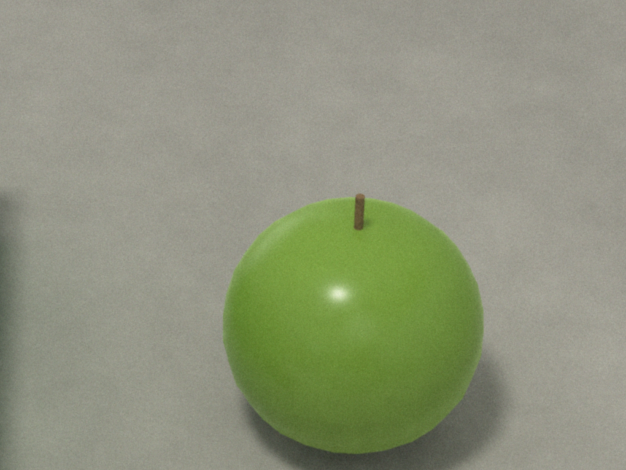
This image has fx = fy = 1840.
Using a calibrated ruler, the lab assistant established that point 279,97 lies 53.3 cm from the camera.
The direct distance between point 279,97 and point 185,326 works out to 10.8 cm.
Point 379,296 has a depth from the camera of 38 cm.
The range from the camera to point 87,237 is 47.5 cm.
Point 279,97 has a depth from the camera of 53.3 cm.
